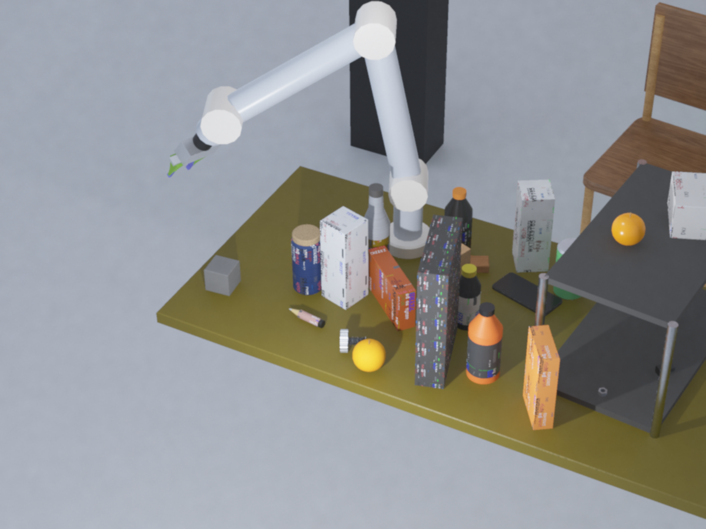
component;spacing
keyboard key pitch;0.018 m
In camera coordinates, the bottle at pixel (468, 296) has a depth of 3 m.
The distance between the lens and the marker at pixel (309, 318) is 3.07 m.
